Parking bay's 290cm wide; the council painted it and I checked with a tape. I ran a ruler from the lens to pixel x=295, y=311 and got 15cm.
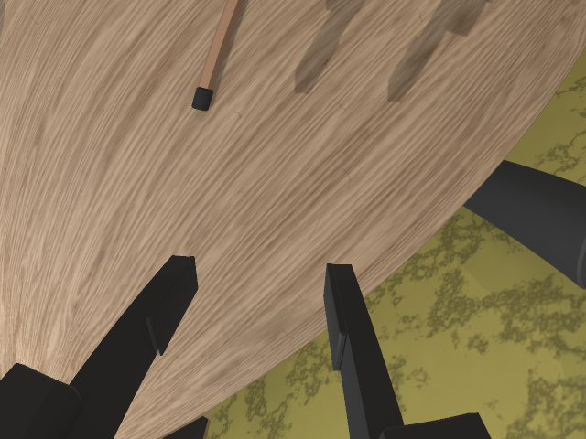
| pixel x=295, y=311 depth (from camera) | 15cm |
